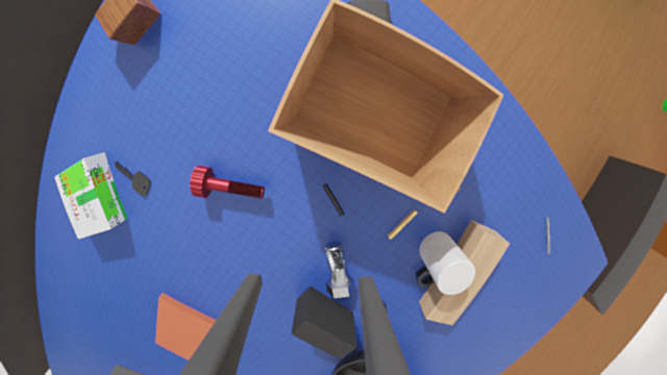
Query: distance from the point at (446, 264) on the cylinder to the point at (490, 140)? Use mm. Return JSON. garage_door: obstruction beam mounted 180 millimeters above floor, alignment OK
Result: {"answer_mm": 127}
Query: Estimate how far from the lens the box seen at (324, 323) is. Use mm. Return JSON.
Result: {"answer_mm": 241}
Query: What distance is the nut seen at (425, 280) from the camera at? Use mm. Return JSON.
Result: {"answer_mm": 276}
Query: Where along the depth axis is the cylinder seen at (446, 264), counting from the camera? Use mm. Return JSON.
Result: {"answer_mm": 212}
